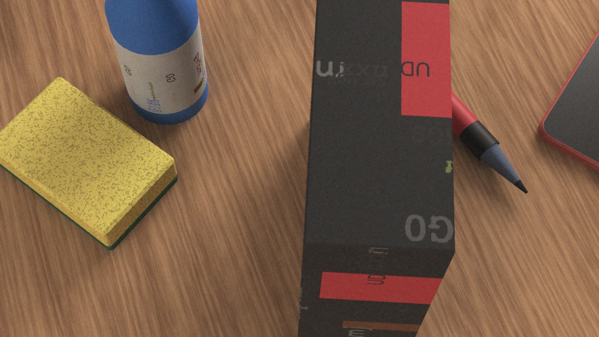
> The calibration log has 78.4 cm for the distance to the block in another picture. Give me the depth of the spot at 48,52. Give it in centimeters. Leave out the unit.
63.4
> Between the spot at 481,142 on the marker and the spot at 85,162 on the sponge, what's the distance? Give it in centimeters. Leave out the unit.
25
